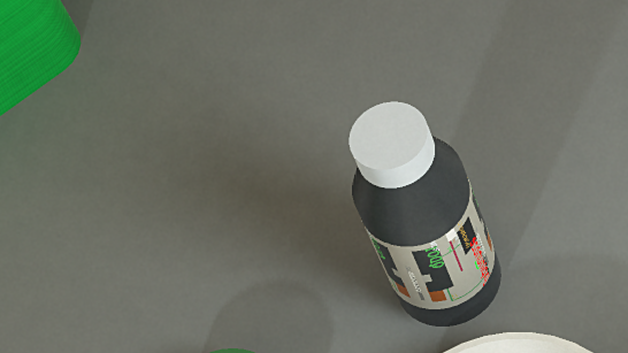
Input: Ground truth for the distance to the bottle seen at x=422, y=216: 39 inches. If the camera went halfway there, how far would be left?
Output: 19.5 inches.
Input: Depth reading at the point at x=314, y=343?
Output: 42.6 inches.
